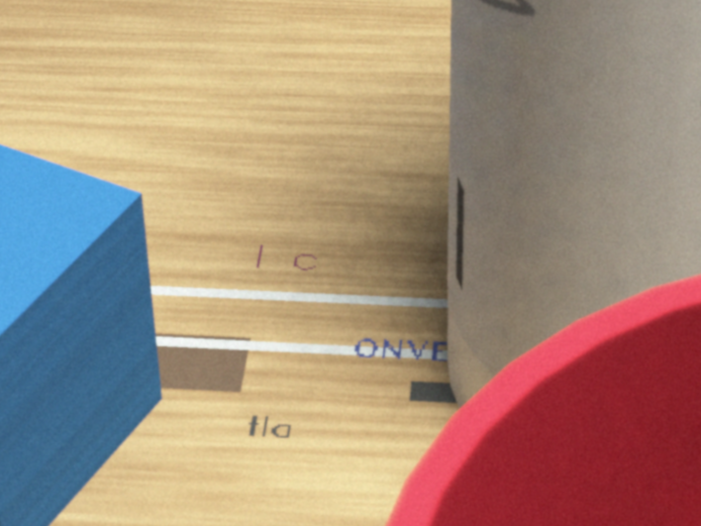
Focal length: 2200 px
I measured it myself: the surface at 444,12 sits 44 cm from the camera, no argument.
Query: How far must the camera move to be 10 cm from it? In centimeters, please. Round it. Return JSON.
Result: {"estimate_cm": 34}
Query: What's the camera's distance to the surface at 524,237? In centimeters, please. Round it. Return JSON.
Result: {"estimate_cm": 31}
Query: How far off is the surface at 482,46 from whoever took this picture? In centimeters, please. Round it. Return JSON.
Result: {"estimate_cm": 30}
